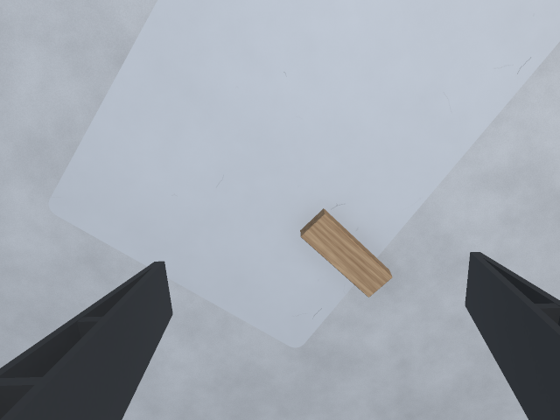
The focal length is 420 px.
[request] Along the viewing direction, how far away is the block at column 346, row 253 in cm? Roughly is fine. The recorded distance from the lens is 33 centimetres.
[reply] The depth is 33 centimetres.
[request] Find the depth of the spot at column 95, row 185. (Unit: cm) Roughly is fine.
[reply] That's 33 centimetres.
